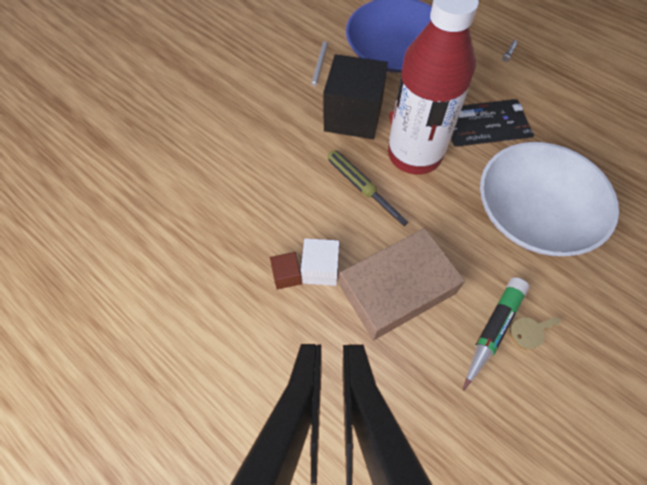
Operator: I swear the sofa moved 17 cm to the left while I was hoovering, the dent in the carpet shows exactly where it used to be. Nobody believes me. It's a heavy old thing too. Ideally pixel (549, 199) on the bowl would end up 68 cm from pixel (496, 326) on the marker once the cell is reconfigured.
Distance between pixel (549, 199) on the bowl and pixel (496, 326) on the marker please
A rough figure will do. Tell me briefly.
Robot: Around 15 cm, point to point.
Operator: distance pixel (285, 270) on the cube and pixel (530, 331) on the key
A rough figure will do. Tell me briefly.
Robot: About 21 cm, straight-line.
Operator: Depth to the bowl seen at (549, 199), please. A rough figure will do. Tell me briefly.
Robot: Approximately 43 cm.
